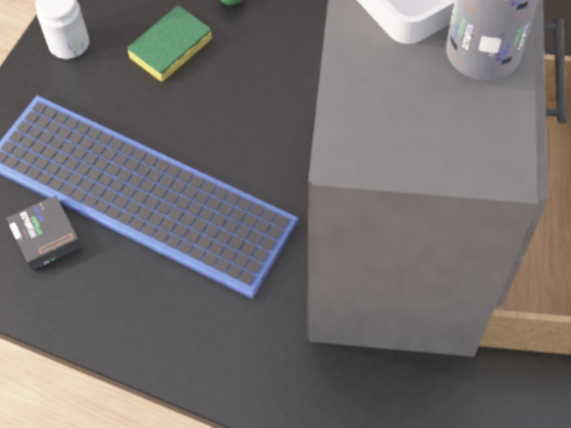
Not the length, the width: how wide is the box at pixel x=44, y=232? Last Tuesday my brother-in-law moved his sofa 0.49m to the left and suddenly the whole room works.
About 0.07m
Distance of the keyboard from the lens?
About 1.39m
